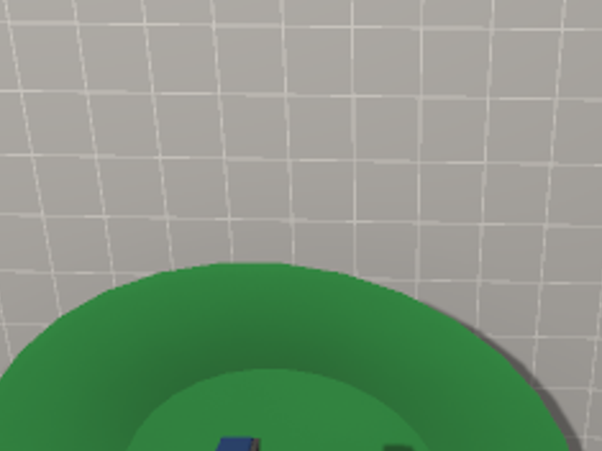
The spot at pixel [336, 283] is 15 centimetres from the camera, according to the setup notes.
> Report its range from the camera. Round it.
15 centimetres.
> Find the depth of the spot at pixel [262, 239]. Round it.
16 centimetres.
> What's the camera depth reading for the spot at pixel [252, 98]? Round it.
15 centimetres.
